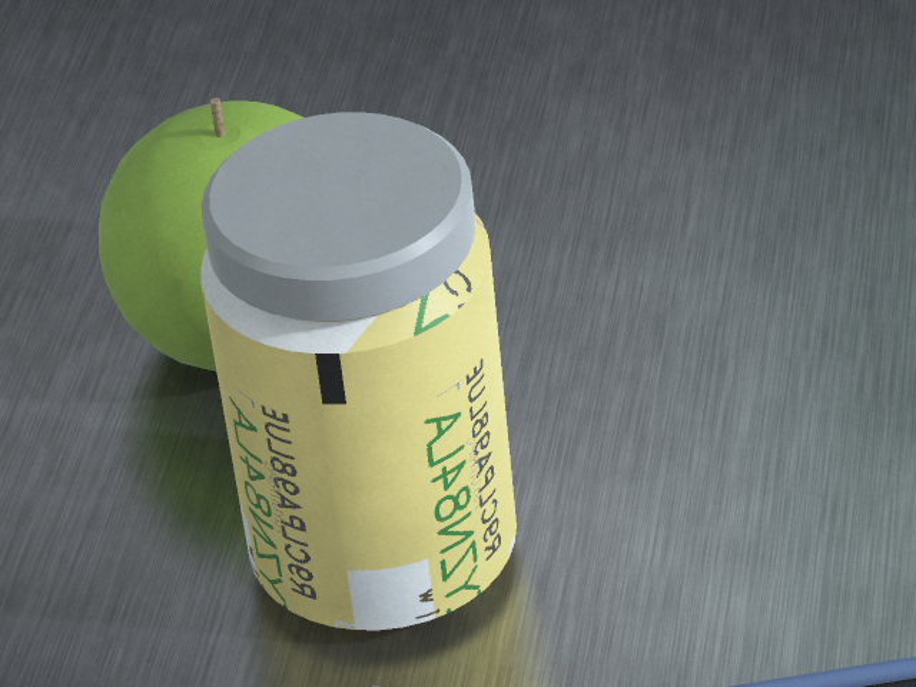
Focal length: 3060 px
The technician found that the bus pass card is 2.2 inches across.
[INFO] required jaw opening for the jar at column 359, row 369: 2.5 inches
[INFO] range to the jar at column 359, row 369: 25.7 inches
